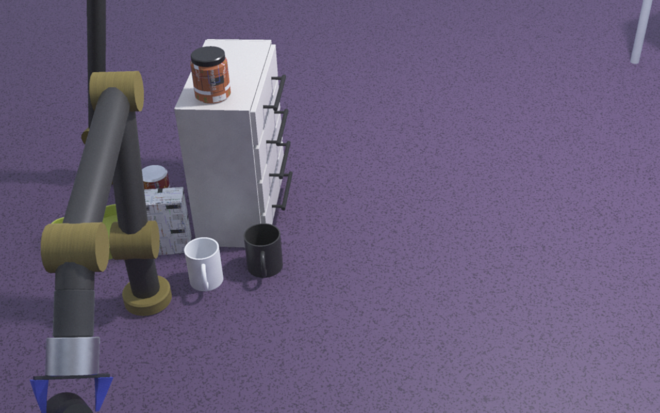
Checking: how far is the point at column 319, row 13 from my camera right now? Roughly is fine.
3.1 m
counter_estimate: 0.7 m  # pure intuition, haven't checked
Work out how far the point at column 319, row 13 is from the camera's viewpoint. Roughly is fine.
3.1 m
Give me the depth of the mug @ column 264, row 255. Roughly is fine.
1.9 m
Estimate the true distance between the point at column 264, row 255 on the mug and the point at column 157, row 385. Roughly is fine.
0.4 m
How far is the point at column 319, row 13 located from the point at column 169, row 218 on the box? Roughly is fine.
1.4 m
